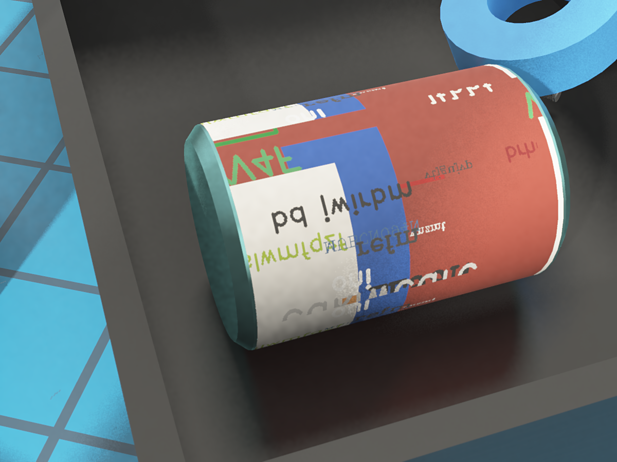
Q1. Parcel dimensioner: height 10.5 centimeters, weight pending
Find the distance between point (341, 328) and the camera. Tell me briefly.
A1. The z-distance from the camera to point (341, 328) is 31.2 centimeters.

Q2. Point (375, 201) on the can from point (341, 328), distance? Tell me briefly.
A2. A string stretched from point (375, 201) on the can to point (341, 328) would measure 6.4 centimeters.

